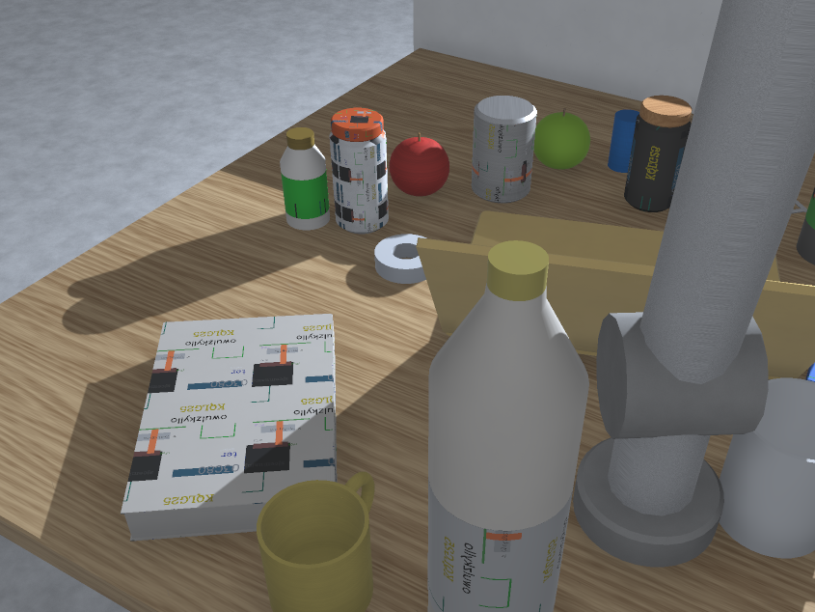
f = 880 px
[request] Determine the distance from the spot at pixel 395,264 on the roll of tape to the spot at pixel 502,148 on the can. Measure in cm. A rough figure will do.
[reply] 21 centimeters.
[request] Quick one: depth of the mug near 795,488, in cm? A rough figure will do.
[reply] 63 centimeters.
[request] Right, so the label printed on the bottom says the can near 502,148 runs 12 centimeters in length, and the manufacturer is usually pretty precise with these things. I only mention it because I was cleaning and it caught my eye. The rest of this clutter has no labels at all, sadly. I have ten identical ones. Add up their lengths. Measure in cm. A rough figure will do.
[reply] 120 centimeters.
